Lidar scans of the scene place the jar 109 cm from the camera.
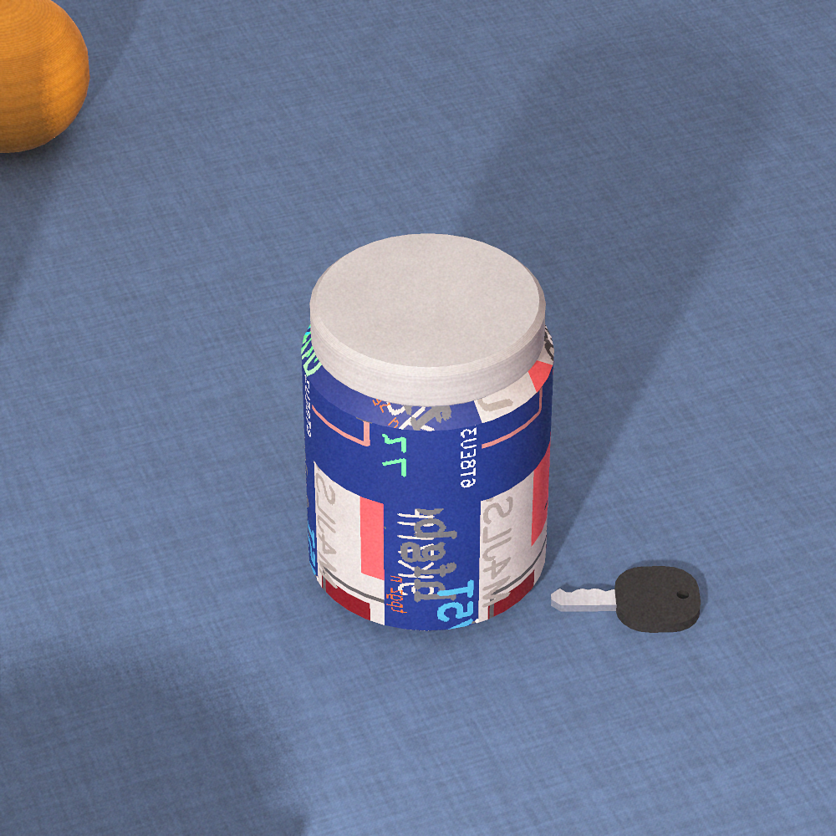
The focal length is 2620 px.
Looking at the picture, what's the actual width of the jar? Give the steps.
Depth ≈ 109.0 cm (as stated)
Edge pixels: (304, 432), (550, 432)
Apparent size = 550 − 304 = 246 px
Physical size = depth × apparent size / focal length = 109.0 × 246 / 2620 = 10.2 cm
